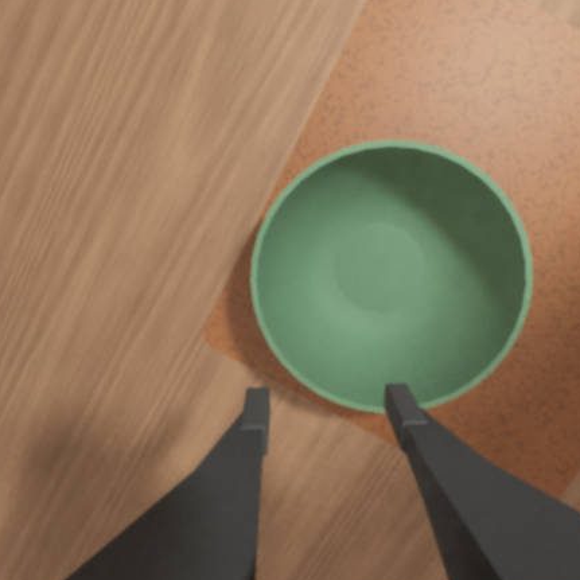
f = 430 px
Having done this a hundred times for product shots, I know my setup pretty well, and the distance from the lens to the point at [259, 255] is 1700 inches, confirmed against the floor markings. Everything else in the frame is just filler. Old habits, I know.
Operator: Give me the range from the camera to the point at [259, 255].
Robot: 1700 inches can't be right. It looks like about 8.1 inches.
